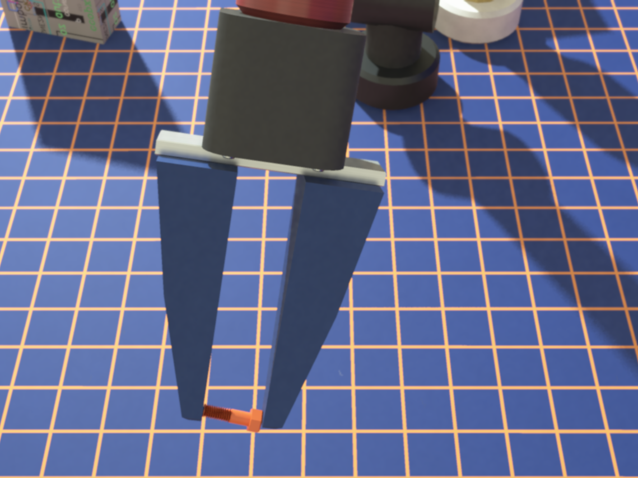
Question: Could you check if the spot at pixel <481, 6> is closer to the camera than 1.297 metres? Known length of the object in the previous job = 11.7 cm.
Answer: yes

